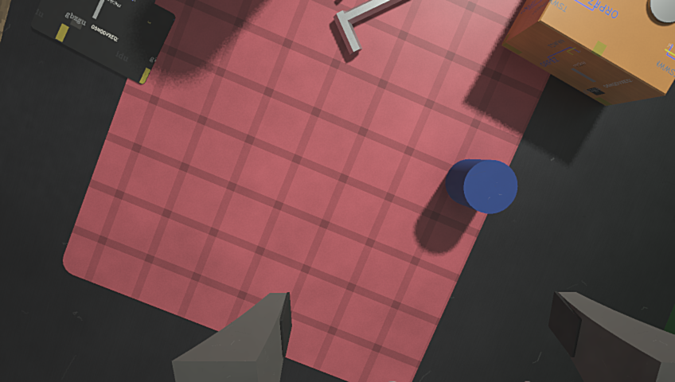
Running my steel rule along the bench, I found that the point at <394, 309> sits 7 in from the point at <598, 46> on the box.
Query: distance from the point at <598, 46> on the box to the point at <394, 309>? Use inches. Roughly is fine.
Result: Straight line: 7 in.
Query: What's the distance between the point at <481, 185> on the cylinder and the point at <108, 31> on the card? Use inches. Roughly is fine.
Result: I get 9 in.
